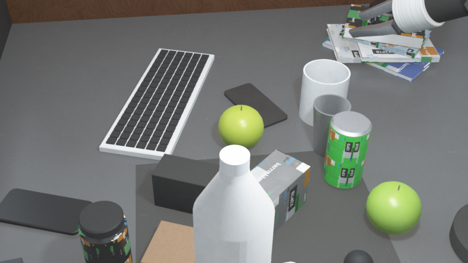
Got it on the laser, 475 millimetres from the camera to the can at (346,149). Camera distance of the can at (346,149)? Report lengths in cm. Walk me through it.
Depth ≈ 47.5 cm (from the question)
Answer: 47.5 cm
